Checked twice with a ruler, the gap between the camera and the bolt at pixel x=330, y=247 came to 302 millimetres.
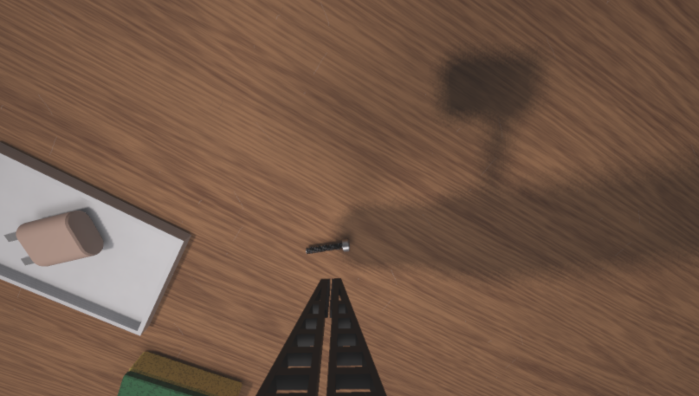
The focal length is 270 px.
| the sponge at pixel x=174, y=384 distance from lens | 338 millimetres |
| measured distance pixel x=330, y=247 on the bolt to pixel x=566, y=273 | 291 millimetres |
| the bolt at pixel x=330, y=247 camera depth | 302 millimetres |
